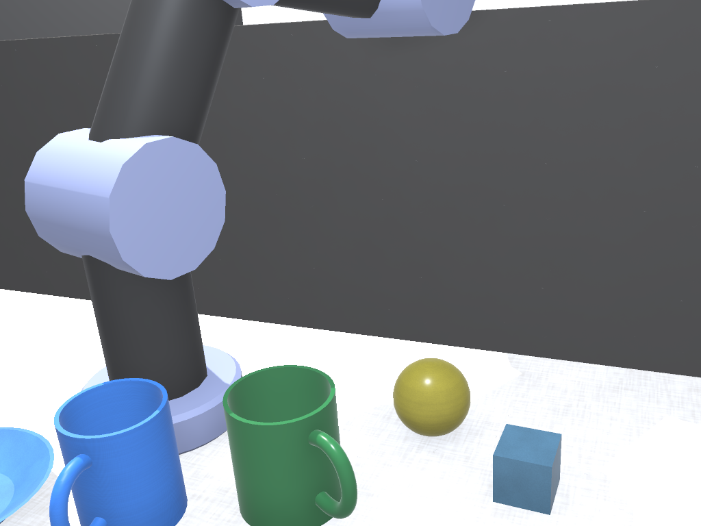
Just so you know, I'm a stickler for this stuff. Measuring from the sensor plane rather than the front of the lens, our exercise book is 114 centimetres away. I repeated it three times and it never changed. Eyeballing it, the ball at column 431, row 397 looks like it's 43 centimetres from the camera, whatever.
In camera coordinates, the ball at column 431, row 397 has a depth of 51 centimetres.
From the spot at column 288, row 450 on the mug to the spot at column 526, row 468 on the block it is 15 centimetres.
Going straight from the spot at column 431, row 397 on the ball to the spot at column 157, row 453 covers 20 centimetres.
